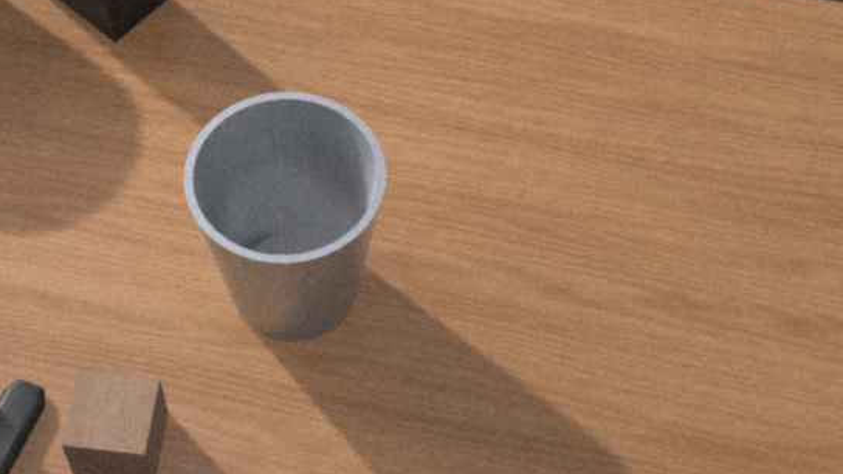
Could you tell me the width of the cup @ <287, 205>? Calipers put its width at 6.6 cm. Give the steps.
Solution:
True size = 6.6 cm (given)
There's nothing to calculate: the width is 6.6 cm.
